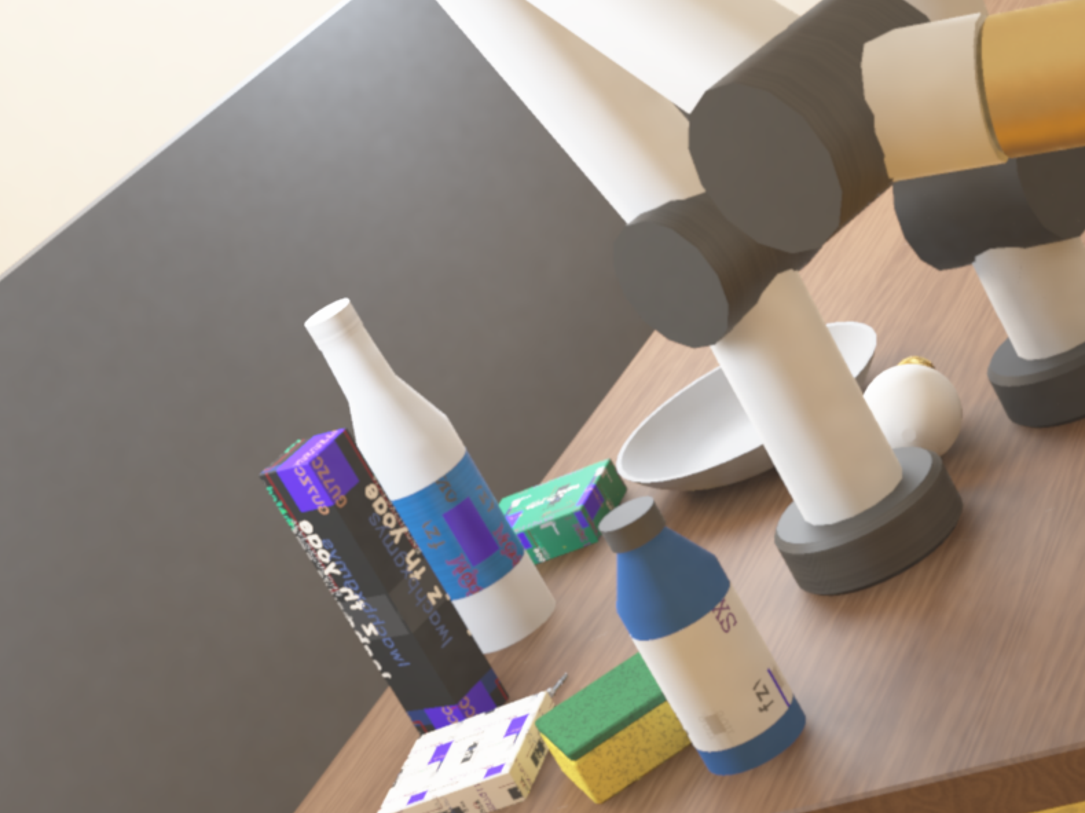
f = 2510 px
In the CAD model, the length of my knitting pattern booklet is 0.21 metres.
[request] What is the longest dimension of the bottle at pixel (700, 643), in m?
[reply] It's about 0.15 metres long.
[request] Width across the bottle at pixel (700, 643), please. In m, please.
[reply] I'd put it at 0.05 metres.
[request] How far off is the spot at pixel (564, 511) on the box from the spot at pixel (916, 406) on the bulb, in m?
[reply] My estimate is 0.29 metres.
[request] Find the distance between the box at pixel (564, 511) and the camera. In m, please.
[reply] 1.63 metres or so.
